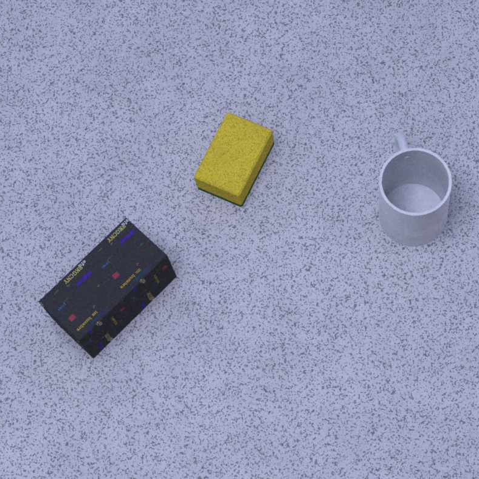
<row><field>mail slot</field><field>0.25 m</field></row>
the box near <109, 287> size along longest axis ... 0.13 m
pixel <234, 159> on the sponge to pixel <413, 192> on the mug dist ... 0.21 m
